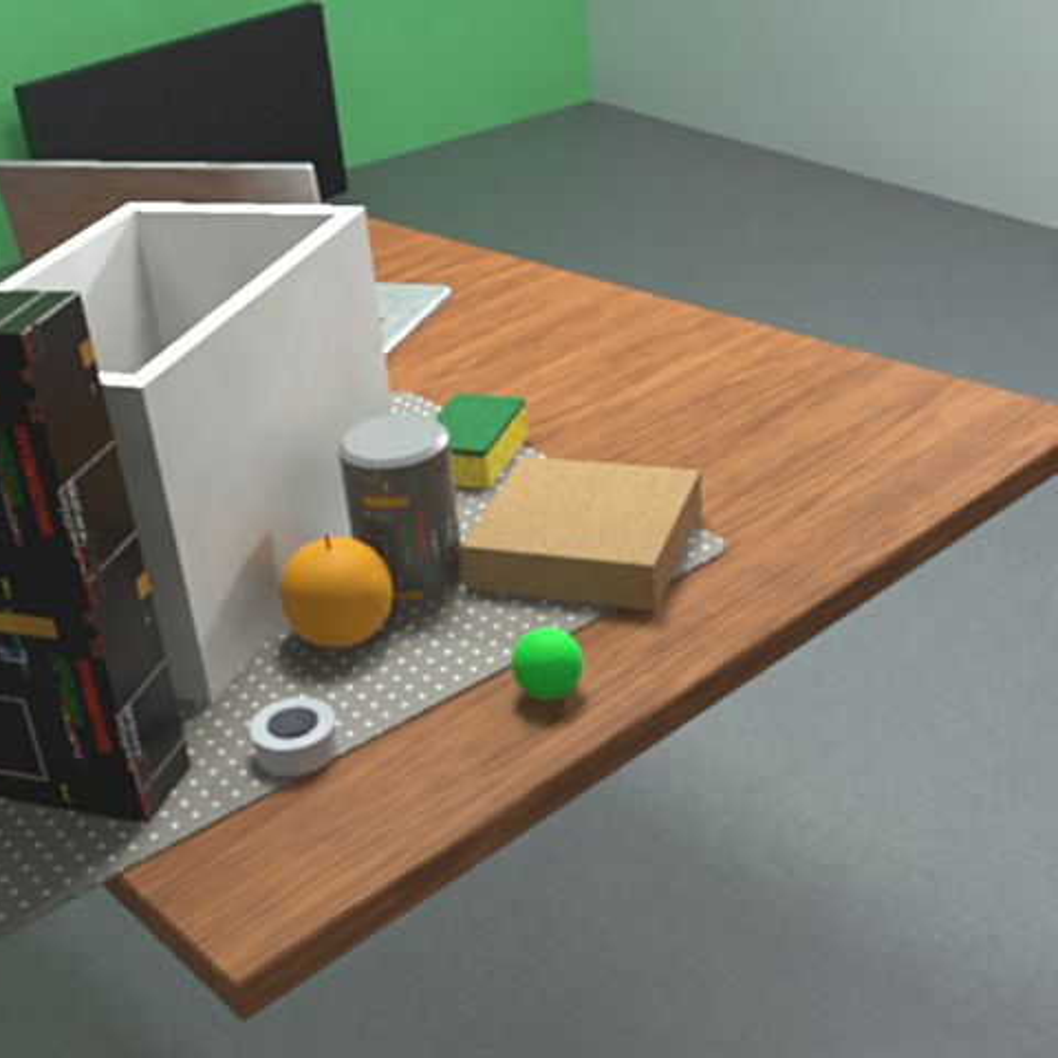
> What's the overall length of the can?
My estimate is 0.126 m.
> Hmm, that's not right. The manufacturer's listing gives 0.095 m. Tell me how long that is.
0.095 m end to end.
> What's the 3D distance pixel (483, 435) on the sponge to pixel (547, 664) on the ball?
It comes to 0.23 m.
